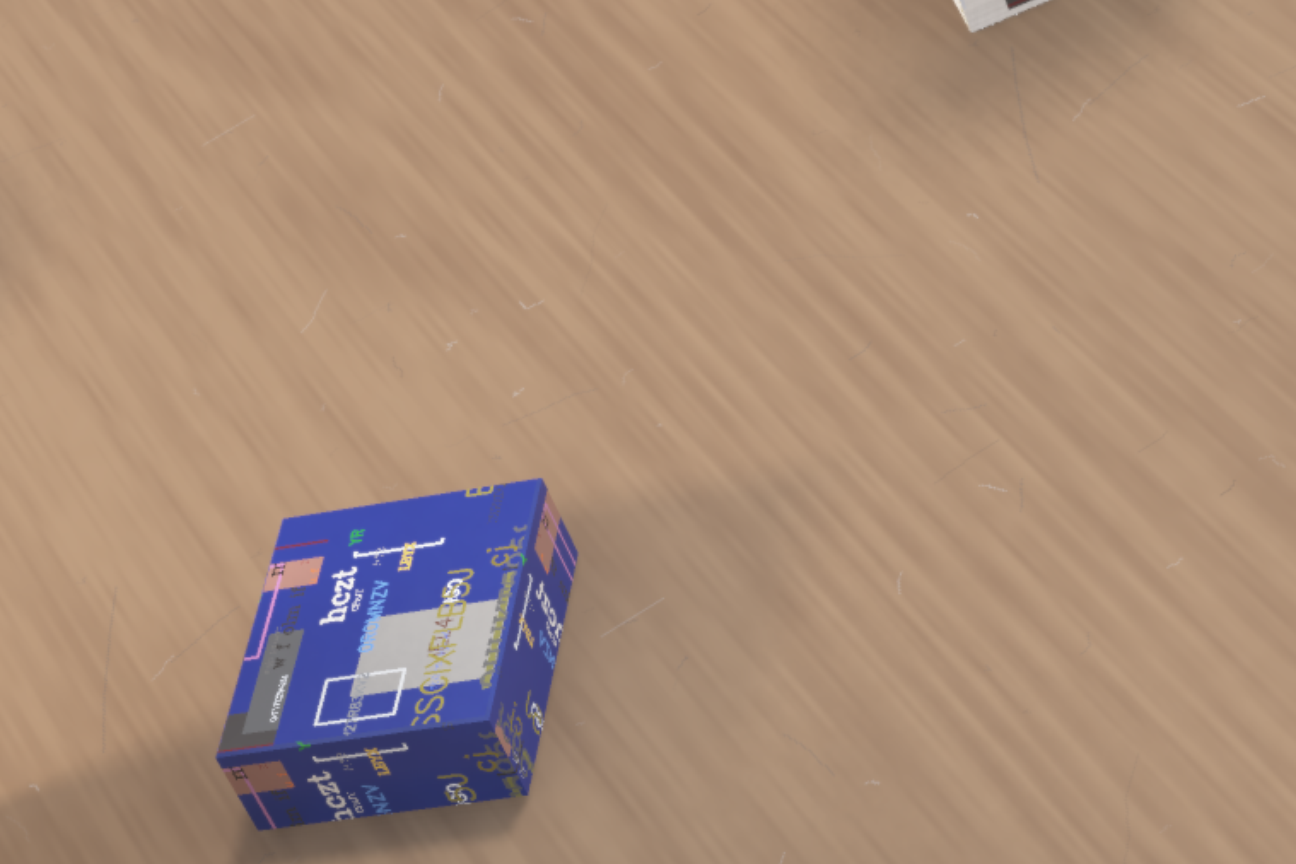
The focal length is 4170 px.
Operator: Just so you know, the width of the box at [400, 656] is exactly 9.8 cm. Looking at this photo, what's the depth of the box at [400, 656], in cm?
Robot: 124.1 cm
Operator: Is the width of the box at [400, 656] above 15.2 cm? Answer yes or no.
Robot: no
